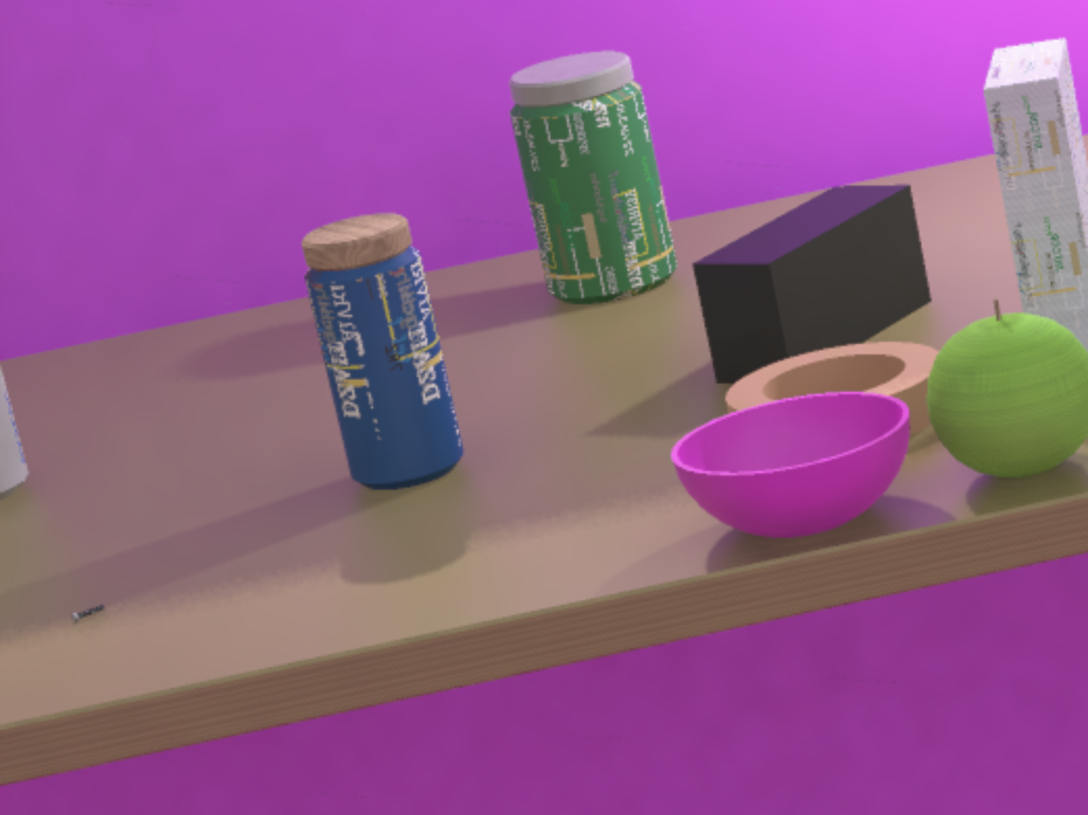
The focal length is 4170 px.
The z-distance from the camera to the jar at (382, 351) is 2.18 m.
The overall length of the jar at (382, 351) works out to 0.14 m.
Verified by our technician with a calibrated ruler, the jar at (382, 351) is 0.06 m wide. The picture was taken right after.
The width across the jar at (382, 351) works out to 0.06 m.
